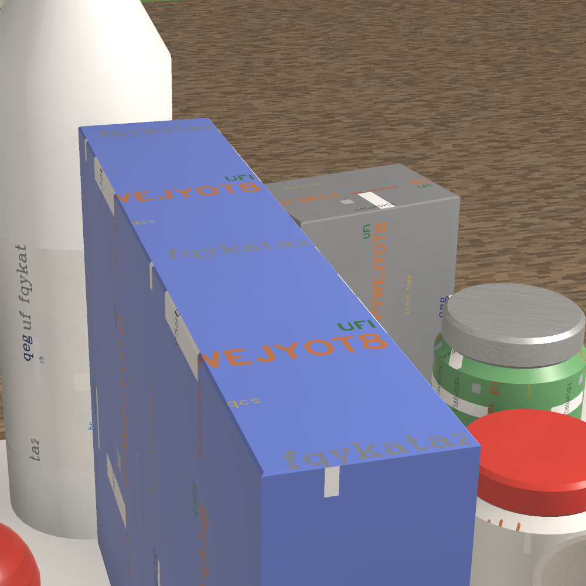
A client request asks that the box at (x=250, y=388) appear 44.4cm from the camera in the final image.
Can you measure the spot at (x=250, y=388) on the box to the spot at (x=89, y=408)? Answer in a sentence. The distance from the spot at (x=250, y=388) on the box to the spot at (x=89, y=408) is 29.4cm.
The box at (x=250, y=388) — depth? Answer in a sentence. The depth at the box at (x=250, y=388) is 37.9cm.
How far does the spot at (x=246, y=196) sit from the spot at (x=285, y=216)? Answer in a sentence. The spot at (x=285, y=216) and the spot at (x=246, y=196) are 2.5cm apart.
